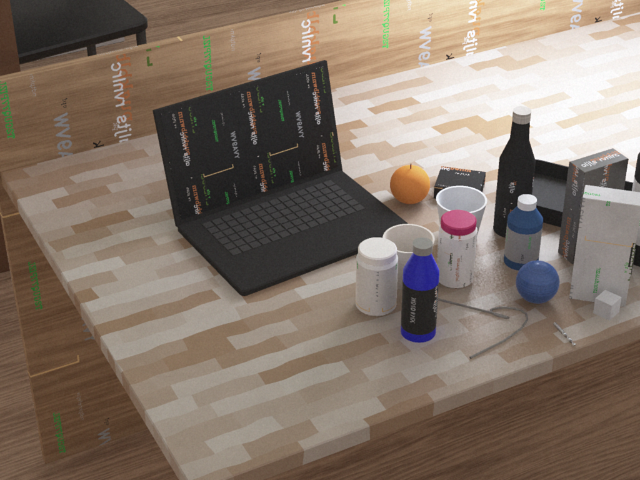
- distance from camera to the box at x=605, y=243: 1.95 metres
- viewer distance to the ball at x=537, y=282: 1.97 metres
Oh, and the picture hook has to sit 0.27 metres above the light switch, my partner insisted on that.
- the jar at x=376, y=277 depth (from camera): 1.94 metres
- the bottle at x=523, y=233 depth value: 2.05 metres
